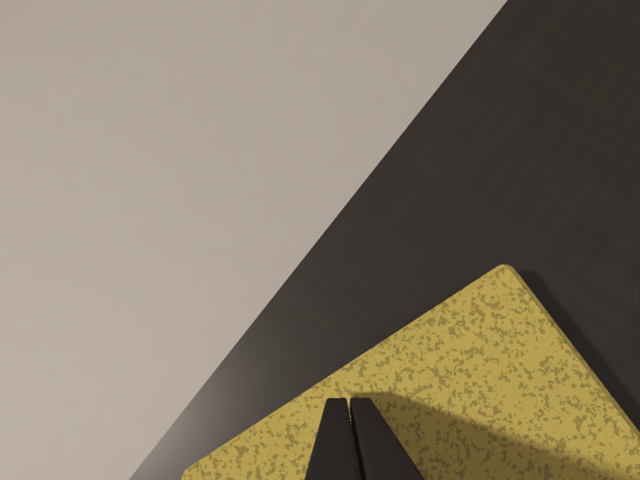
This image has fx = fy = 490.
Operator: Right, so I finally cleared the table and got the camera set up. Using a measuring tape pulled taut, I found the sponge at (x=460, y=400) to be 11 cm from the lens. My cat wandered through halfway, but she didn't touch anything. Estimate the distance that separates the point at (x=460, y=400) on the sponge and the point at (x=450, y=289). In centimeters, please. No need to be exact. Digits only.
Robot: 4
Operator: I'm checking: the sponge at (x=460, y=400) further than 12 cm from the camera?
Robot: No
